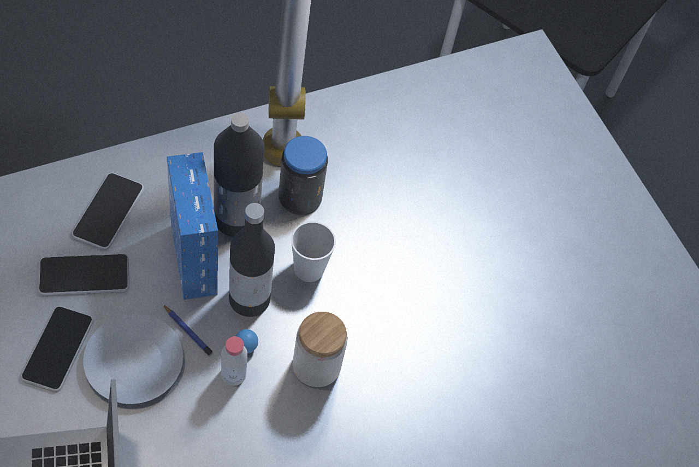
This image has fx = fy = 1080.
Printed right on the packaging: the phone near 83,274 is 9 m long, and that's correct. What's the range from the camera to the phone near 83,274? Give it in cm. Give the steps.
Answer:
9 m can't be right, so I'll go by the picture.
True size ≈ 15.9 cm
Edge pixels: (39, 276), (128, 272)
Size in the image = sqrt((128 - 39)^2 + (276 - 272)^2) = 89 px
Distance from the camera = focal length * true size / size in the image = 1080 * 15.9 / 89 = 192.9 cm
